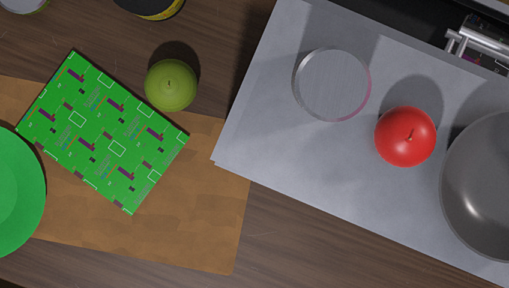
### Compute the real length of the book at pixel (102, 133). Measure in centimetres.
21.1 centimeters

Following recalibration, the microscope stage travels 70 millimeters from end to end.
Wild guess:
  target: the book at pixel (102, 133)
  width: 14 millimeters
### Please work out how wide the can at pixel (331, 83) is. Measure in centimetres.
7.3 centimeters

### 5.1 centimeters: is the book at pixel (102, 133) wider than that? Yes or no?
yes

